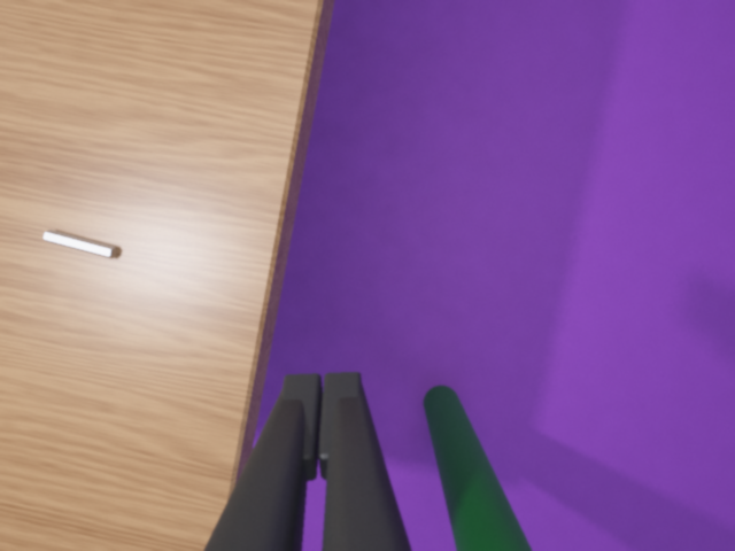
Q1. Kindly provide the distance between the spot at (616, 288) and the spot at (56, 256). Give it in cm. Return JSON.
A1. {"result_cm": 117.9}

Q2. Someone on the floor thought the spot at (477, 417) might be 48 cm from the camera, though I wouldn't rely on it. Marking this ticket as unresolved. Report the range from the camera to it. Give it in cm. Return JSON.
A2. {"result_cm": 116.8}

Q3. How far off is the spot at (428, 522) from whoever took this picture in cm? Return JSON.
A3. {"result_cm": 118.7}

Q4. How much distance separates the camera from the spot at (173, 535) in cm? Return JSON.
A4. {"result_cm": 23.6}

